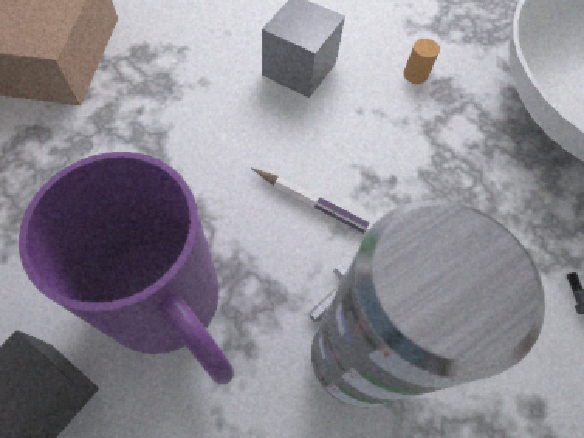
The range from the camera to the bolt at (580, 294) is 10 in.
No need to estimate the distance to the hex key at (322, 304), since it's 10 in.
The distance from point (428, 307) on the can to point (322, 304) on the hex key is 5 in.
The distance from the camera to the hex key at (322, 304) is 10 in.
